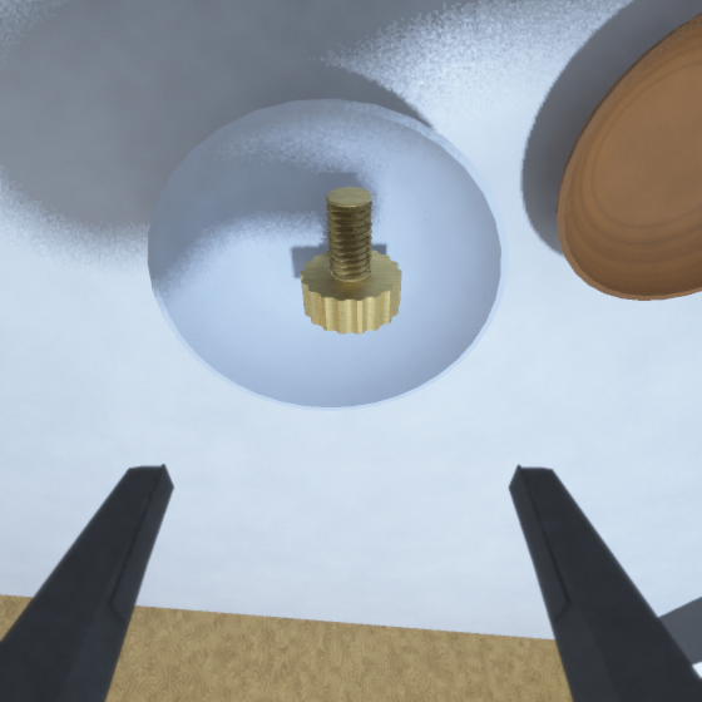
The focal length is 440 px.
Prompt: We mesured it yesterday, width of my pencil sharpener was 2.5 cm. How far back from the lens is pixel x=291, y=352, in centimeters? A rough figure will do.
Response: 26 cm

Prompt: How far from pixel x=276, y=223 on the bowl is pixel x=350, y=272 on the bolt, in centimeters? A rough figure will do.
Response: 5 cm

